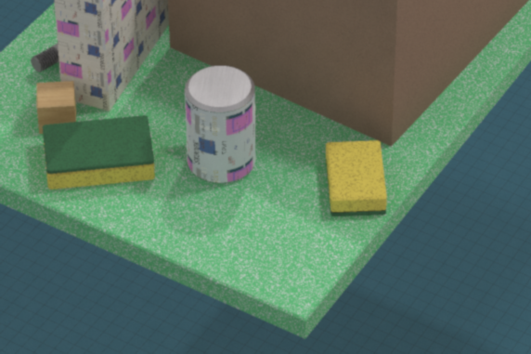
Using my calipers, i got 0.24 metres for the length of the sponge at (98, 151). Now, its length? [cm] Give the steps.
Real size = 24.0 cm (from the question)
Answer: 24.0 cm
